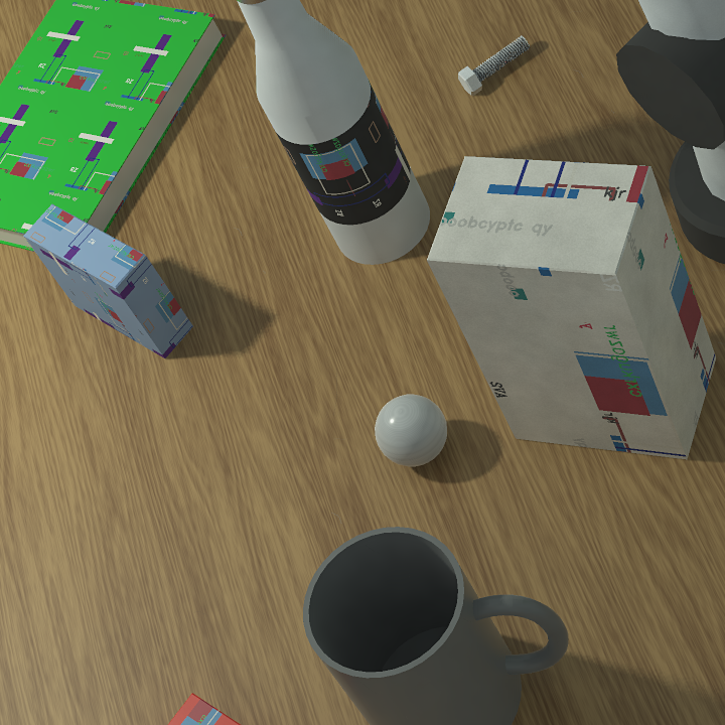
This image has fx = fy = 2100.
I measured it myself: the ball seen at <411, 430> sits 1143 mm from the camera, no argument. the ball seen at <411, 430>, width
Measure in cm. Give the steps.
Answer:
Distance from the camera = 114.3 cm (as stated)
Edge pixels: (375, 430), (446, 430)
Size in pixels = 446 − 375 = 71 px
True size = distance from the camera × size in pixels ÷ focal length = 114.3 × 71 ÷ 2100 = 3.9 cm
